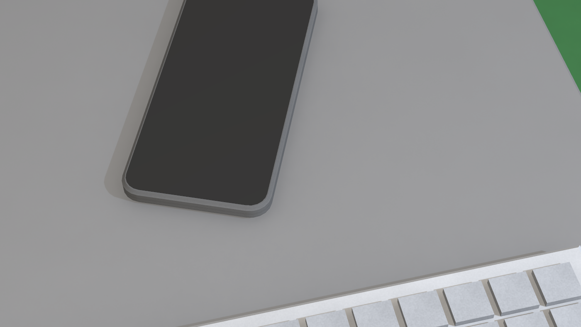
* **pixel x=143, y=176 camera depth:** 18.9in
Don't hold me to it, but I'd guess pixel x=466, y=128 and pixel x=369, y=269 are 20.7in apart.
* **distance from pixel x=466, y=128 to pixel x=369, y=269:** 3.6in
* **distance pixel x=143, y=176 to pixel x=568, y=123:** 7.9in
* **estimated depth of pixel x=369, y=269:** 18in
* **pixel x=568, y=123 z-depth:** 19.9in
